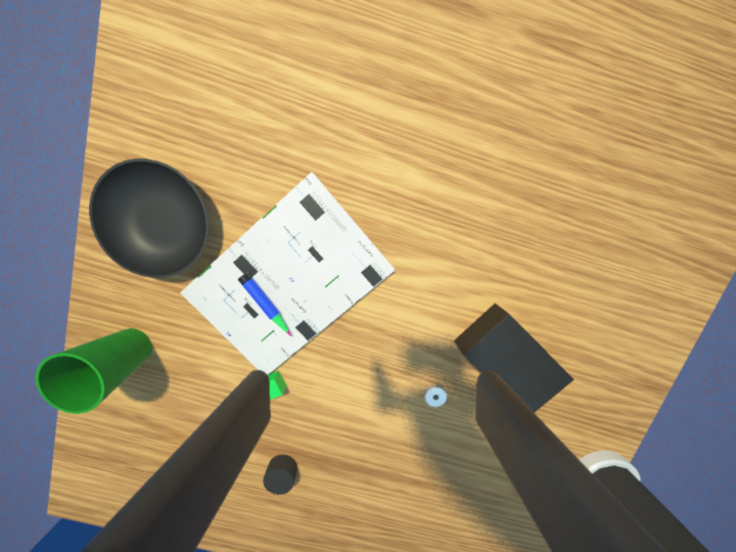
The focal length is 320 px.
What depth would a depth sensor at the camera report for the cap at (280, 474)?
437 millimeters
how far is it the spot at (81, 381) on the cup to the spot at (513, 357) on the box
499 millimeters
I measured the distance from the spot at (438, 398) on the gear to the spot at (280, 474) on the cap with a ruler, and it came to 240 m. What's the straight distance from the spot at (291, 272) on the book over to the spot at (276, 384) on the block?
145 millimeters
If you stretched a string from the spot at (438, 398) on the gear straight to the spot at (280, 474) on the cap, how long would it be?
About 236 millimeters, going by the photo. Is 240 m a typo?
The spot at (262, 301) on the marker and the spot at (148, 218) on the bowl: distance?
166 millimeters
